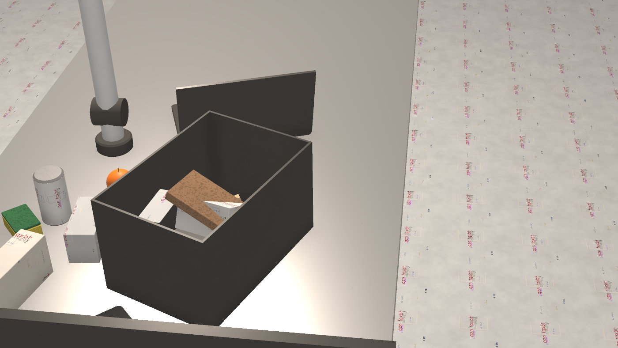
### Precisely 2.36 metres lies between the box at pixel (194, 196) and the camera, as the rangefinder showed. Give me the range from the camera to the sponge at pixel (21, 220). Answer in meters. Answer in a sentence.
The camera is 2.59 metres from the sponge at pixel (21, 220).

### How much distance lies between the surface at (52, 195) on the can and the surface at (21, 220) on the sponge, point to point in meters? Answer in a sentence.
I get 0.12 metres.

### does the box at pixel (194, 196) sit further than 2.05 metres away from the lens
yes

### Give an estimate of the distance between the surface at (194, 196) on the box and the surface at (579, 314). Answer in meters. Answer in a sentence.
I get 1.97 metres.

